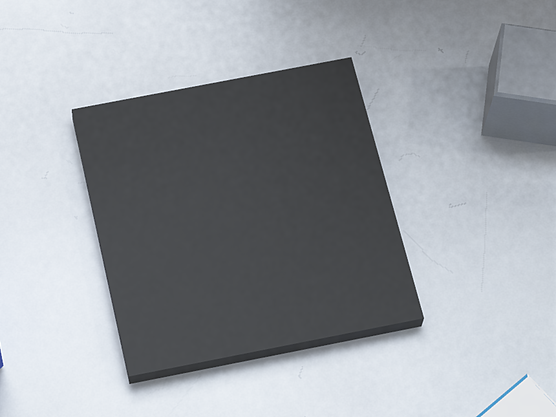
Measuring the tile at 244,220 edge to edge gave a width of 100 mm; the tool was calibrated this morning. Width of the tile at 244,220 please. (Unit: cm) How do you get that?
Real size ≈ 10.0 cm (your figure)
No estimate is needed, so the answer is 10.0 cm.
